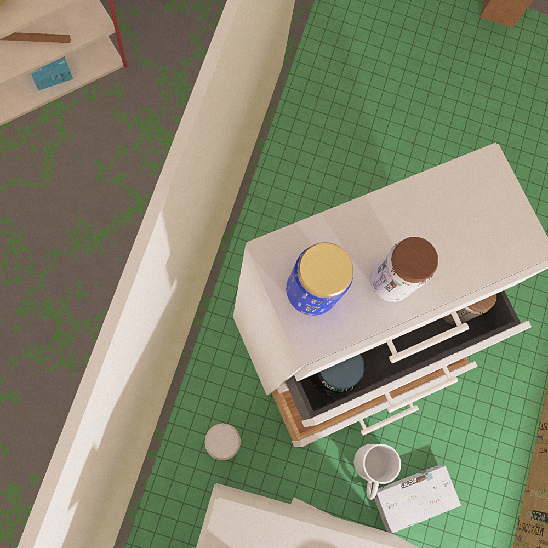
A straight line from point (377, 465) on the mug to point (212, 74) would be 934 millimeters long.
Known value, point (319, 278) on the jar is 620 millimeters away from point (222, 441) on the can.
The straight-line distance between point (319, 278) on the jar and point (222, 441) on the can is 620 millimeters.
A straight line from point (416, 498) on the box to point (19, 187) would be 1490 millimeters long.
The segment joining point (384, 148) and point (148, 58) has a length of 1045 millimeters.
